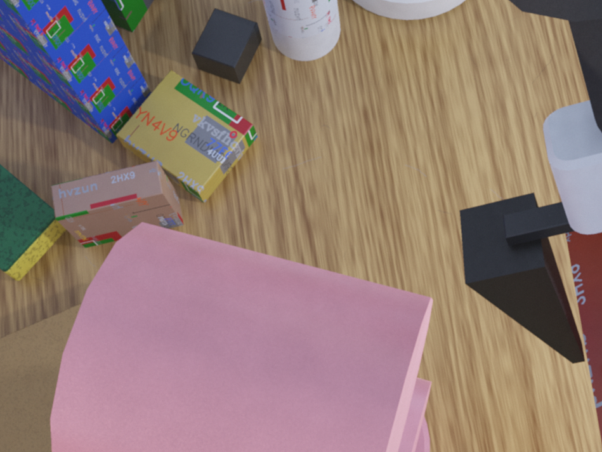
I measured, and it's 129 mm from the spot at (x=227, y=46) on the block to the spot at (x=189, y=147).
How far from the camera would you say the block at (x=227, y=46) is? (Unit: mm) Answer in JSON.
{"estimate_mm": 1143}

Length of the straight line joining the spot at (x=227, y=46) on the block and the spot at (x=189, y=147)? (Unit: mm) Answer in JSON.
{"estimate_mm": 129}

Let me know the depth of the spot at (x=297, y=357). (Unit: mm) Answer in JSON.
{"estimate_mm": 401}

